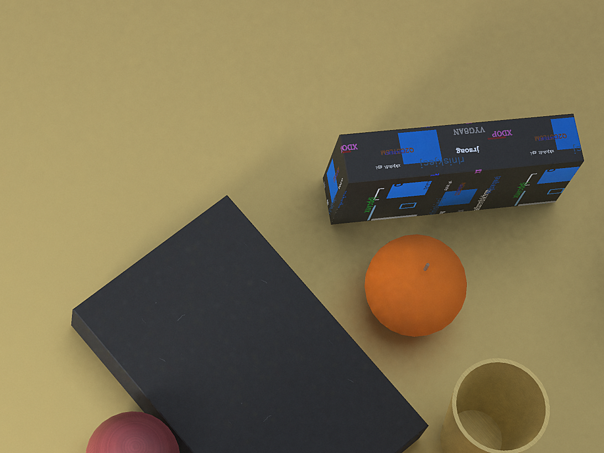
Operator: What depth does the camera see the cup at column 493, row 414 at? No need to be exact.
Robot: 1.4 meters.
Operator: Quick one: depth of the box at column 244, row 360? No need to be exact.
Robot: 1.4 meters.
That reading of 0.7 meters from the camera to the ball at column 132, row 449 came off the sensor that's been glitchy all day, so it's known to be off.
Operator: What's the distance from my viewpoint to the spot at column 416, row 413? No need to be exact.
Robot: 1.4 meters.
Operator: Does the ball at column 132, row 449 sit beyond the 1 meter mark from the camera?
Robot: Yes.
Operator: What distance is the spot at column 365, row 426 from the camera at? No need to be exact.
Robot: 1.4 meters.
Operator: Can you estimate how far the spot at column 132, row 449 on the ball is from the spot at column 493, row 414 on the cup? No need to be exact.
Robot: 0.3 meters.
